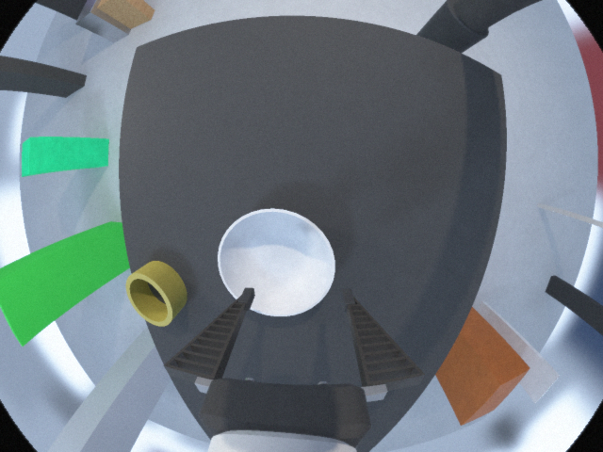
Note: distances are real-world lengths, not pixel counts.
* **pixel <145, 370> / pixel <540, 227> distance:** 3.515m
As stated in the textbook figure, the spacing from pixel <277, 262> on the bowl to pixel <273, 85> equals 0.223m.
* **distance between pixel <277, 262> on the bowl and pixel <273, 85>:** 0.223m
